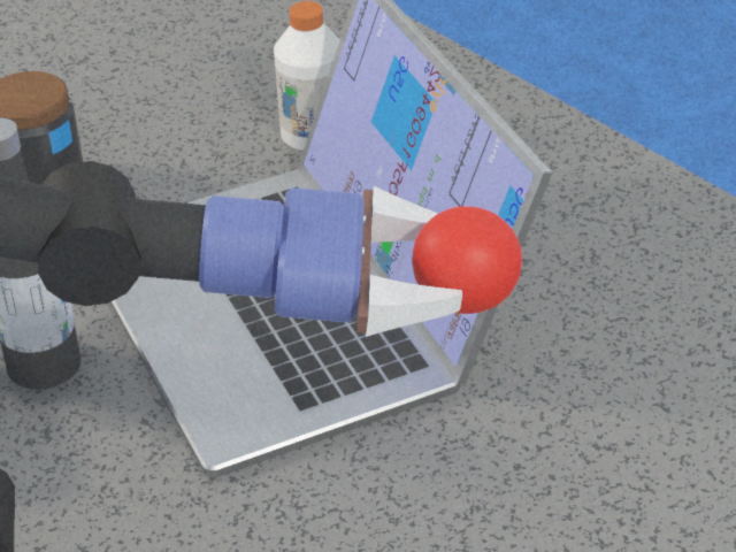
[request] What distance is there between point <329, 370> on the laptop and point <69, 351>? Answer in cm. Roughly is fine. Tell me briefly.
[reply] approx 21 cm
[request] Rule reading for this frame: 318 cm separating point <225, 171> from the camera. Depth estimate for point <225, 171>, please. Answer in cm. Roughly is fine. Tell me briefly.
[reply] 318 cm.
